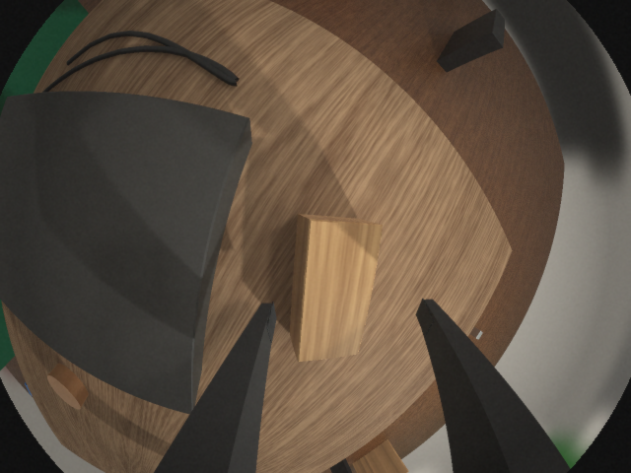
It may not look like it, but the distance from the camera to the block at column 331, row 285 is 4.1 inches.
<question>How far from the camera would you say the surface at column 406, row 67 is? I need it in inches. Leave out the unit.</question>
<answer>38.1</answer>
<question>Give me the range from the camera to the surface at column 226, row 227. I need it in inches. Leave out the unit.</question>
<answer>4.5</answer>
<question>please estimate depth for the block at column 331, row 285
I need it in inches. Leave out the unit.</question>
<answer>4.1</answer>
